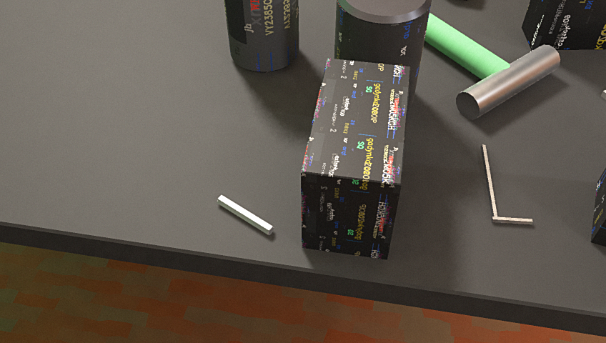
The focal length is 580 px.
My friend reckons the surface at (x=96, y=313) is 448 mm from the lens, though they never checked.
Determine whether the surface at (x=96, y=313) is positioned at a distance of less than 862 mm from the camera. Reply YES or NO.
NO
